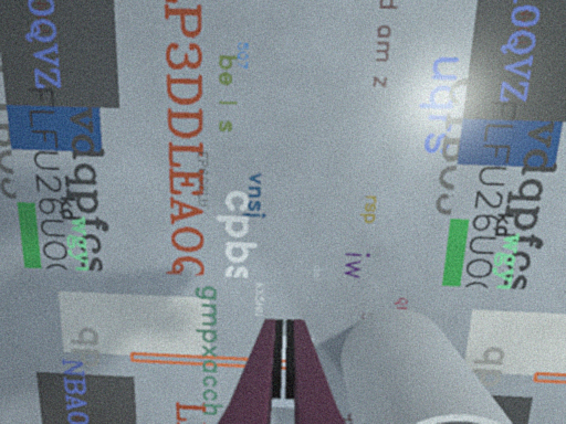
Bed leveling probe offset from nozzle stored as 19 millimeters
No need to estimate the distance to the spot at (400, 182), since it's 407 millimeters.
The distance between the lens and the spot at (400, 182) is 407 millimeters.
